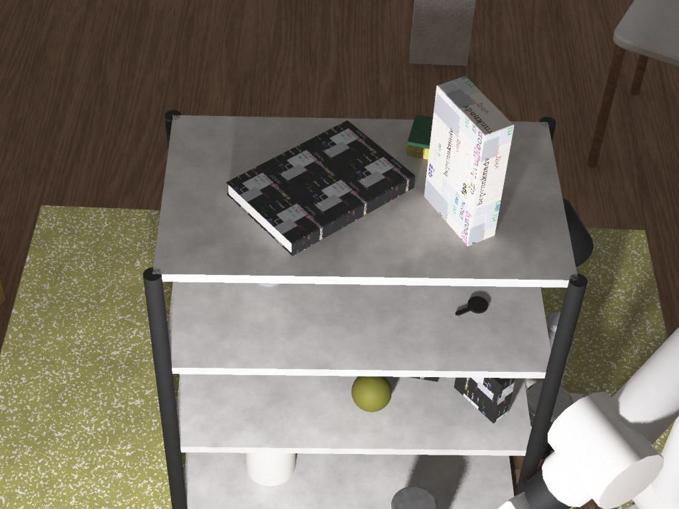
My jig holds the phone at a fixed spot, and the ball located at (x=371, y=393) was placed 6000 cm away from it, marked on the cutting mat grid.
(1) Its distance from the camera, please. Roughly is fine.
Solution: Roughly 169 cm. The 6000 cm figure must have the wrong number or unit.
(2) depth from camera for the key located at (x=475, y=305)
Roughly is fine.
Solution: Around 163 cm.
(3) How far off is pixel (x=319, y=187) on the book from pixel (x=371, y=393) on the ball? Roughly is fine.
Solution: Roughly 34 cm in a straight line.
